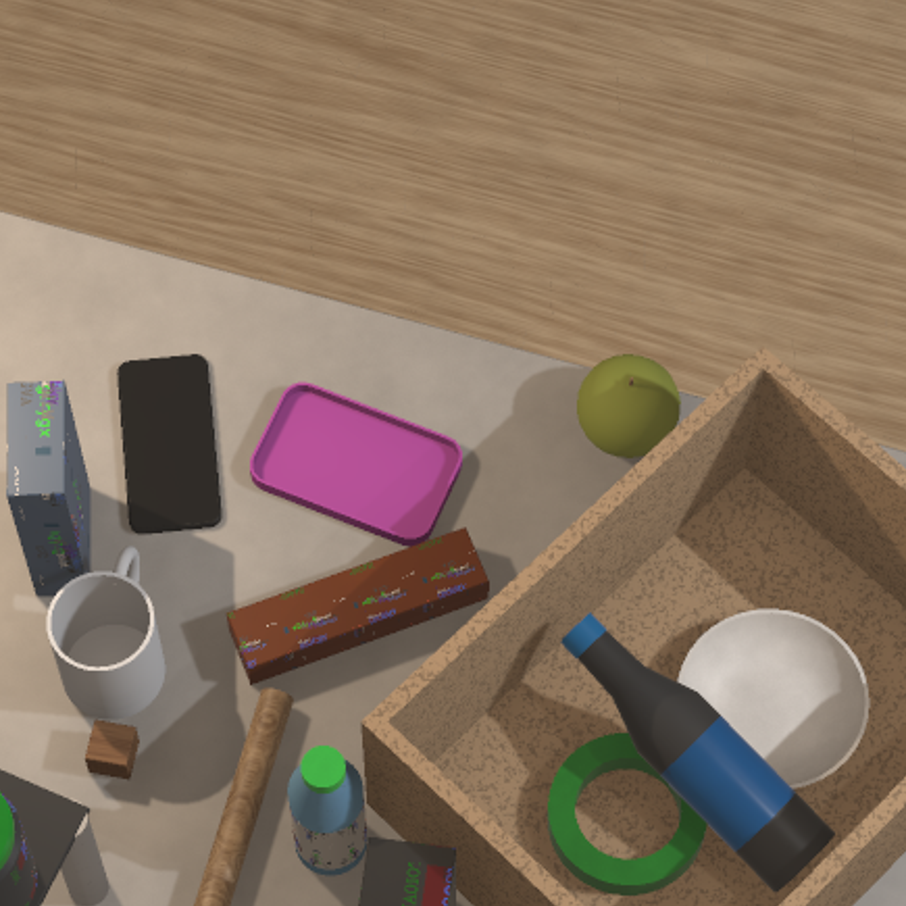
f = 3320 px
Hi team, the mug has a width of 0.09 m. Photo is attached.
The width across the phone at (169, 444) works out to 0.08 m.
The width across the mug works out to 0.09 m.
